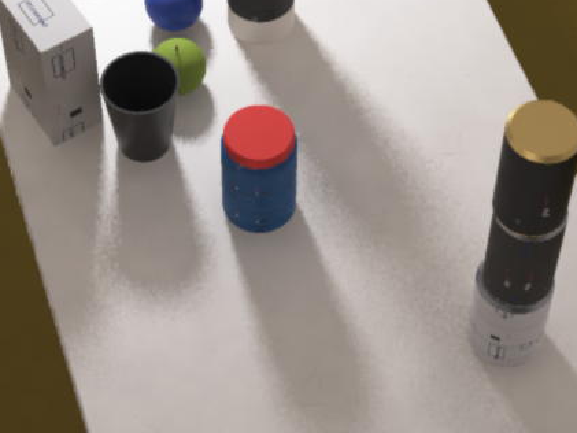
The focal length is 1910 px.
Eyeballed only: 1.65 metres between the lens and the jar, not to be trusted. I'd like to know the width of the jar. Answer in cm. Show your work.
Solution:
Depth: about 190.3 cm
Opposite edges: (221, 168), (296, 168)
Apparent span = 296 - 221 = 75 px
Real span = depth * apparent span / focal length = 190.3 * 75 / 1910 = 7.5 cm
